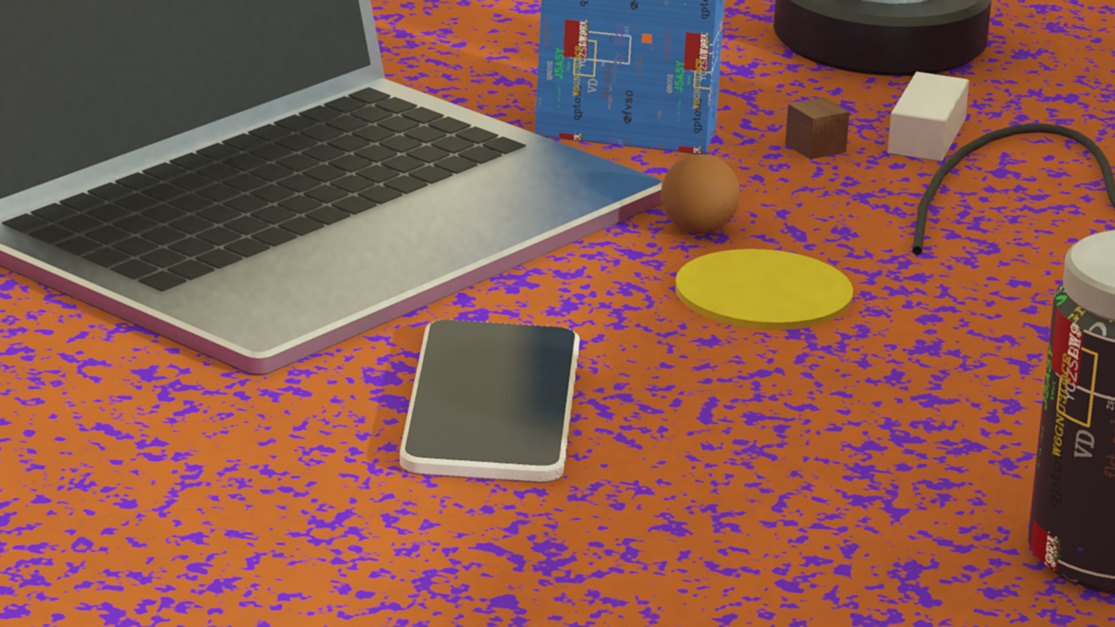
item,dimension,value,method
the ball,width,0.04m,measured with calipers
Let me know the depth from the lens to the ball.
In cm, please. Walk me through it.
Real span = 4.0 cm (as stated)
Edges: (661, 194), (739, 194)
Span in the image = 739 - 661 = 78 px
Focal length ≈ 4000 px
Distance = focal length * real span / span in the image = 4000 * 4.0 / 78 = 205.1 cm
